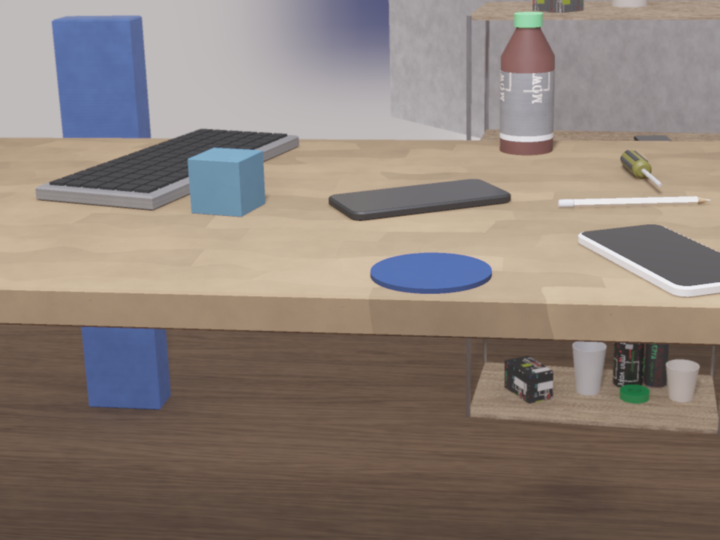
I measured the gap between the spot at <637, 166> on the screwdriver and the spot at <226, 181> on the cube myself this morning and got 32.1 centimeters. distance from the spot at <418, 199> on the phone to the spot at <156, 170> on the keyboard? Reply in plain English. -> Measured point to point, the spot at <418, 199> on the phone and the spot at <156, 170> on the keyboard are 22.2 centimeters apart.
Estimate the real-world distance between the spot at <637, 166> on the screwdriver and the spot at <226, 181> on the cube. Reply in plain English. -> As the crow flies, the spot at <637, 166> on the screwdriver to the spot at <226, 181> on the cube is 32.1 centimeters.
